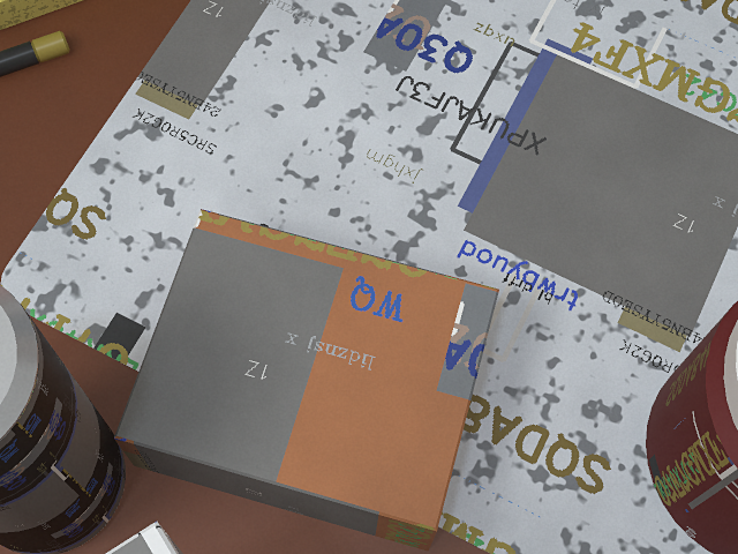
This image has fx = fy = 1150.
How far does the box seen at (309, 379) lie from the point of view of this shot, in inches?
~15 in.
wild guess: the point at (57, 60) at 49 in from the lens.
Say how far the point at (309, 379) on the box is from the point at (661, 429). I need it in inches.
~5 in.
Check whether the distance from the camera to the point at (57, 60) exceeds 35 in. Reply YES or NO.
NO.
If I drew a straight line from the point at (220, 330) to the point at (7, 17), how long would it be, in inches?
~7 in.
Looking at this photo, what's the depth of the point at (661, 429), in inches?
~15 in.
